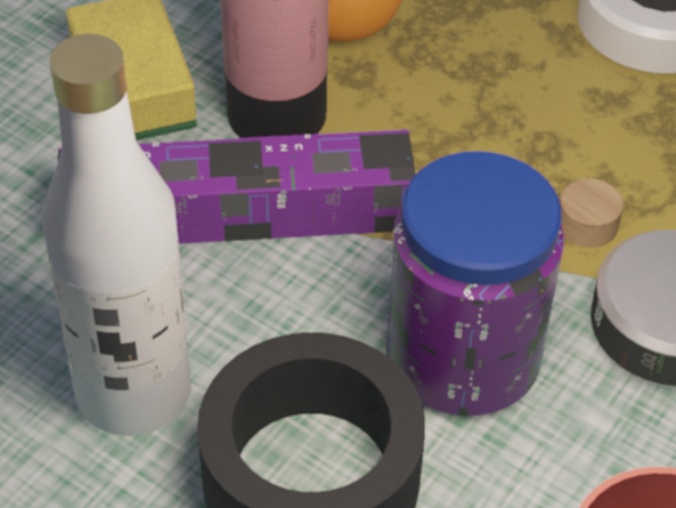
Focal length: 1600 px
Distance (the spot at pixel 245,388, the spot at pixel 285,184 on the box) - 0.14 metres
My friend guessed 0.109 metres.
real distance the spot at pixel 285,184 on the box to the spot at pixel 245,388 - 0.14 metres
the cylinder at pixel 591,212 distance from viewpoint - 0.886 metres
